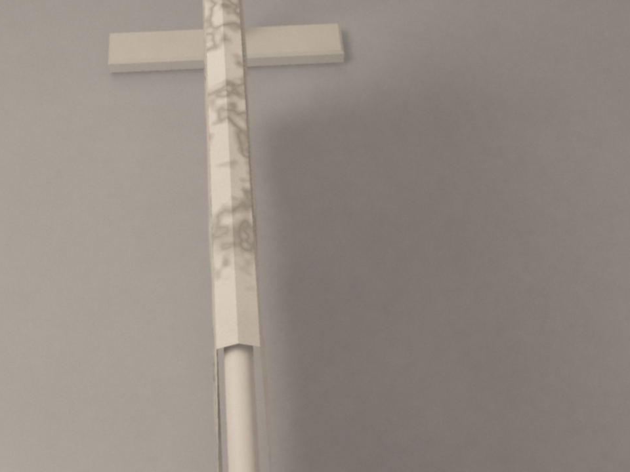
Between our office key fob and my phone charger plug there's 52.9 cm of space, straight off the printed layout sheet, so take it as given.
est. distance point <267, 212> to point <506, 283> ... 15 cm.
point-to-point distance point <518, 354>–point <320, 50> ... 25.5 cm.
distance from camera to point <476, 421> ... 57.6 cm.
